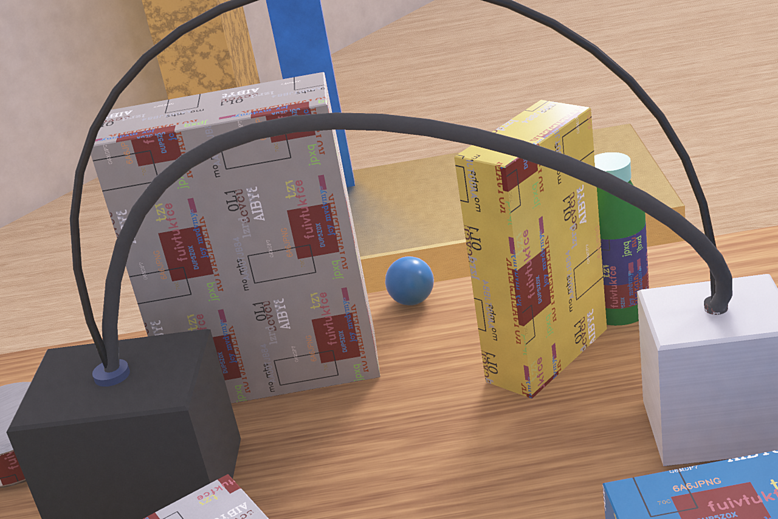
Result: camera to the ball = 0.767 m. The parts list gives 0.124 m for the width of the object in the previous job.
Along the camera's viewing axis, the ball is 0.767 m out.
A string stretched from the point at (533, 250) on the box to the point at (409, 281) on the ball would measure 0.148 m.
